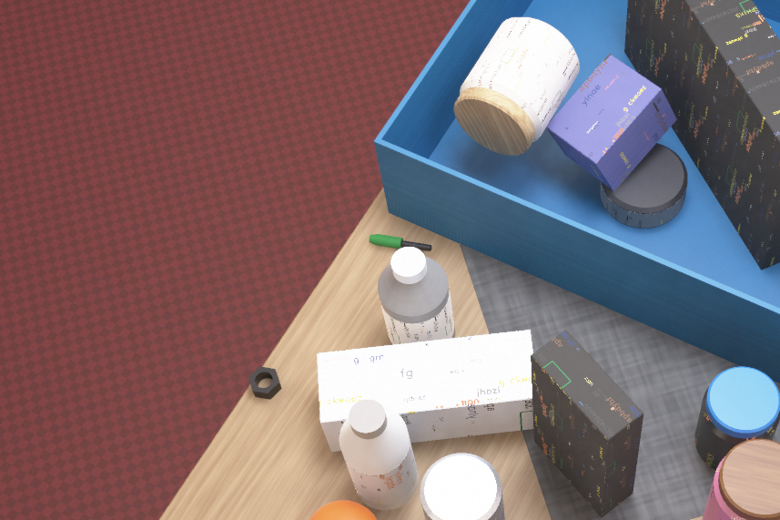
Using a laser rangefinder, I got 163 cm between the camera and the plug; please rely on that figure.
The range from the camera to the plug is 163 cm.
